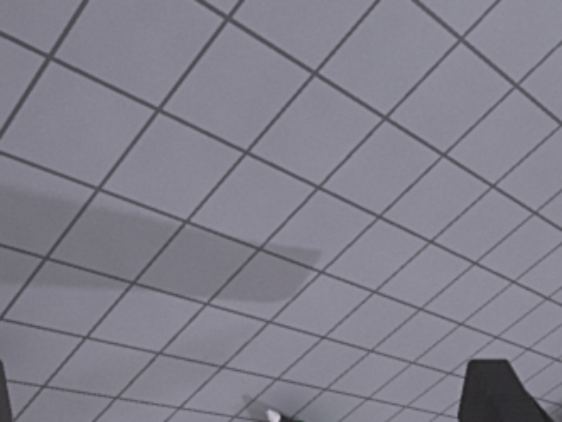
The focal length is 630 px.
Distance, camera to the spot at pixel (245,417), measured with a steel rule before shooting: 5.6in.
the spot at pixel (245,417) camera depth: 5.6in.
